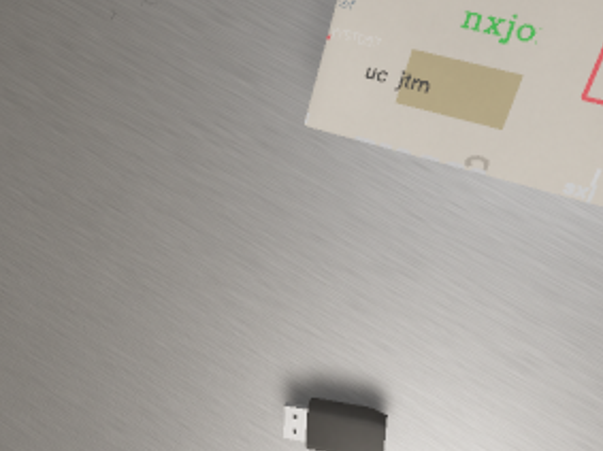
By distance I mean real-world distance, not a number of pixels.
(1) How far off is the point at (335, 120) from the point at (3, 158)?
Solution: 5.3 inches.
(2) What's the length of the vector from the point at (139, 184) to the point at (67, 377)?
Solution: 3.8 inches.
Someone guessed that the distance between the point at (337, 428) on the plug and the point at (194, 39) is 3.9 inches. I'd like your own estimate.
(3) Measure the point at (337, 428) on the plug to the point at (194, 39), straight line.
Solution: 5.8 inches.
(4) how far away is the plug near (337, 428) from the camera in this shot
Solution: 9.5 inches.
